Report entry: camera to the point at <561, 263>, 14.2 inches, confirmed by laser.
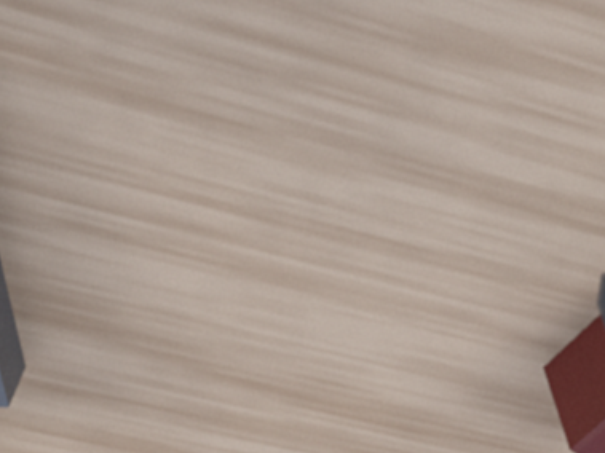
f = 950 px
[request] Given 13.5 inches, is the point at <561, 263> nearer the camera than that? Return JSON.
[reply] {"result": false}
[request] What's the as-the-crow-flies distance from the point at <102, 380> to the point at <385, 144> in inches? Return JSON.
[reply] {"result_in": 6}
